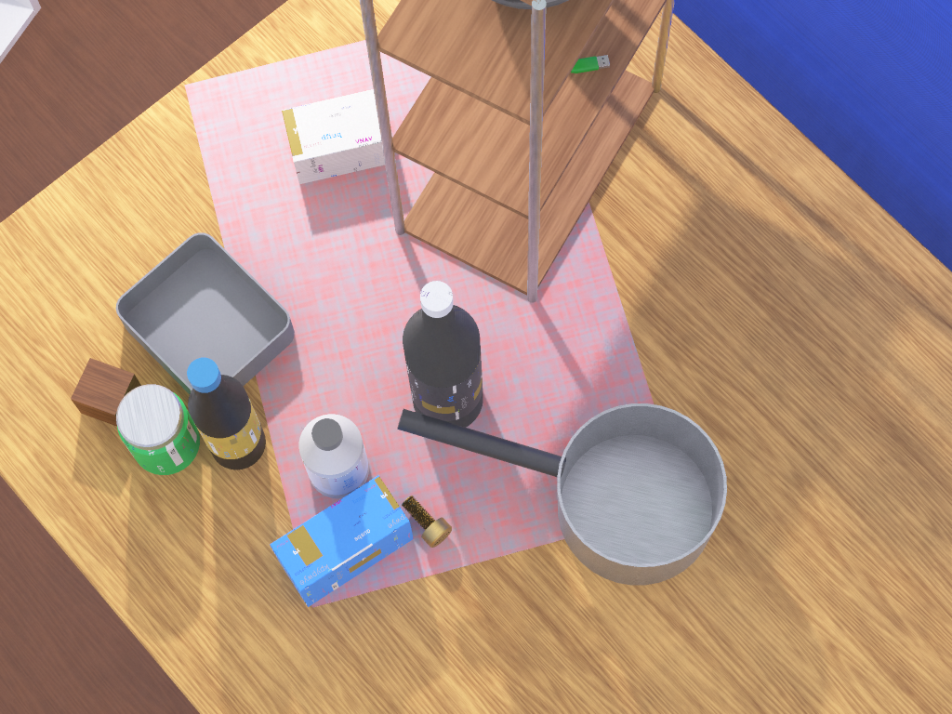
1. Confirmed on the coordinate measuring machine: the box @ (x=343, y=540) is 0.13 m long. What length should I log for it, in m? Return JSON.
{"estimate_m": 0.13}
